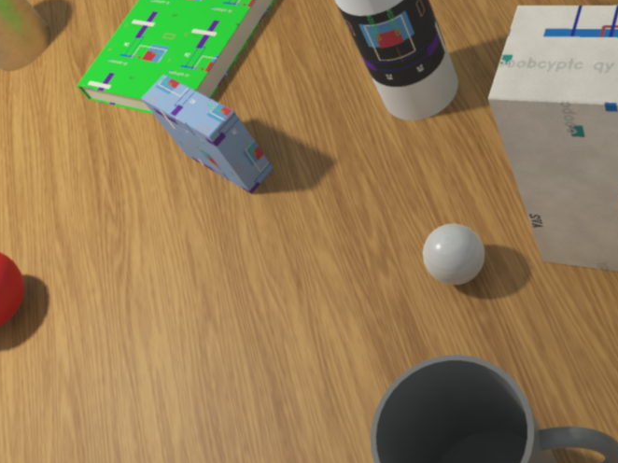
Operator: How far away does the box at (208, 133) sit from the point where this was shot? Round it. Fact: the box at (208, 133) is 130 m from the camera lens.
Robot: About 0.66 m, going by the photo. Is 130 m a typo?
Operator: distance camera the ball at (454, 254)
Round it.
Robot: 0.58 m
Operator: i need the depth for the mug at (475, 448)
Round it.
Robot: 0.54 m
